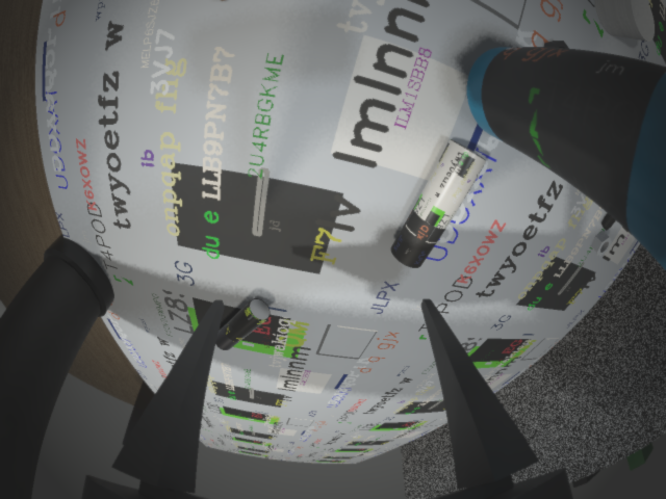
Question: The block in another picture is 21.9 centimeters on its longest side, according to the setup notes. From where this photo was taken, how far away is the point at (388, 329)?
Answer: 21.1 centimeters

